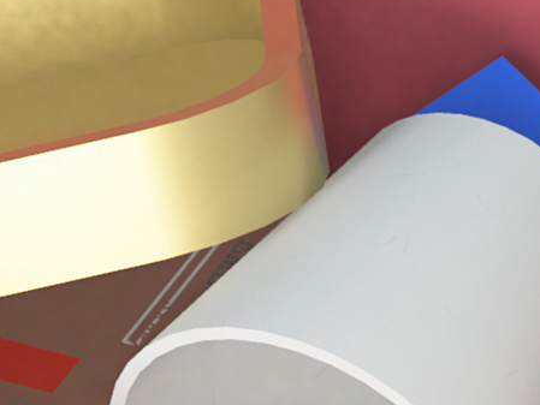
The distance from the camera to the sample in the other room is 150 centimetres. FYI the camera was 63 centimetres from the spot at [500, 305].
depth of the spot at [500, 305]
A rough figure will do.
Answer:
63 centimetres
